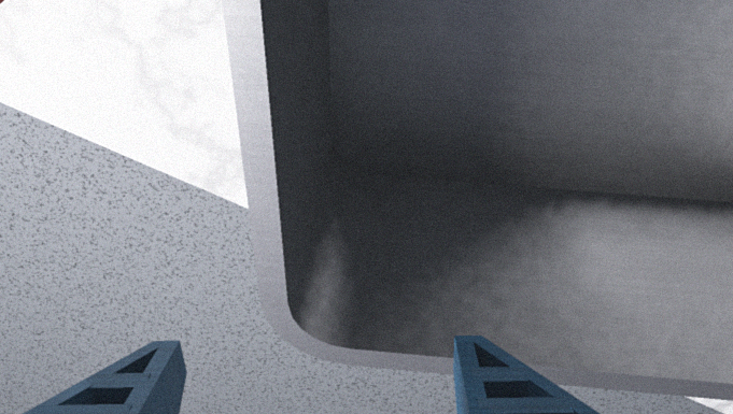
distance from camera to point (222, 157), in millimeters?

About 234 mm

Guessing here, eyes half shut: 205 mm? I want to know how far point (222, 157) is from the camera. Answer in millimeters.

About 234 mm

